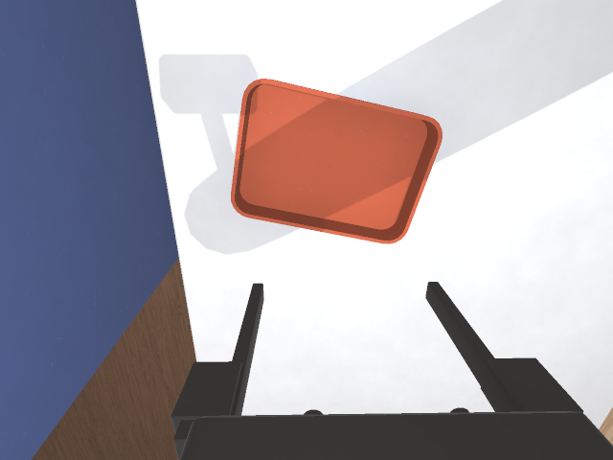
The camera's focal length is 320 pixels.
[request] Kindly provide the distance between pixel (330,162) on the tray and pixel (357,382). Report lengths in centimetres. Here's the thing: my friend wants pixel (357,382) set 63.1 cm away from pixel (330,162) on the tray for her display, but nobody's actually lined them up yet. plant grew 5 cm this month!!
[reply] Measured point to point, pixel (330,162) on the tray and pixel (357,382) are 33.1 cm apart.
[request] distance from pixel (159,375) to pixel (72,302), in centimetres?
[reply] Going straight from pixel (159,375) to pixel (72,302) covers 102.9 cm.
